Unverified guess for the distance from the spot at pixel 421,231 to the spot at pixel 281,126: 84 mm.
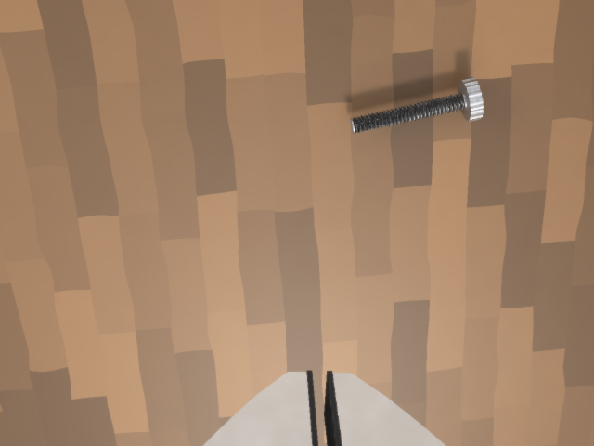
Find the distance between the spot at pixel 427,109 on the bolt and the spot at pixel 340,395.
approx. 141 mm
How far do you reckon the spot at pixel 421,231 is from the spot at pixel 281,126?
approx. 66 mm
